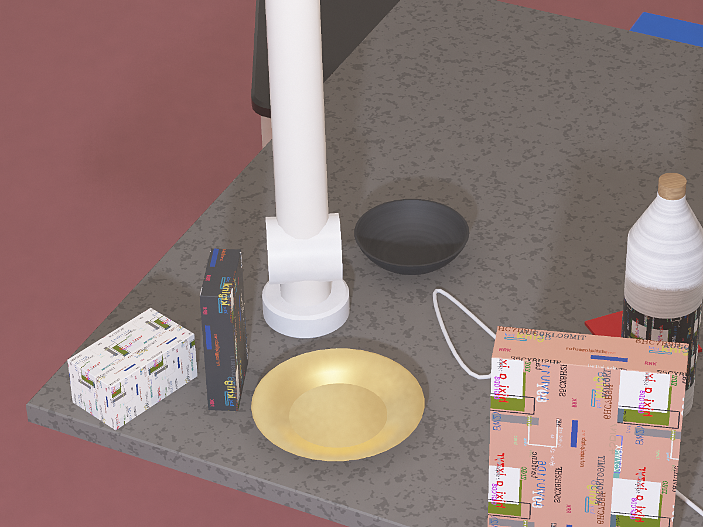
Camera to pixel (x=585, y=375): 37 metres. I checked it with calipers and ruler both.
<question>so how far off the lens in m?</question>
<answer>Roughly 2.25 metres. The 37 metres figure must have the wrong number or unit.</answer>
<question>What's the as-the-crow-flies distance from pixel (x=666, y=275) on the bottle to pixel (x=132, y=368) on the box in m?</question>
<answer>~0.62 metres</answer>
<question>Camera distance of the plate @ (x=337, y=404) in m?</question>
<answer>2.59 metres.</answer>
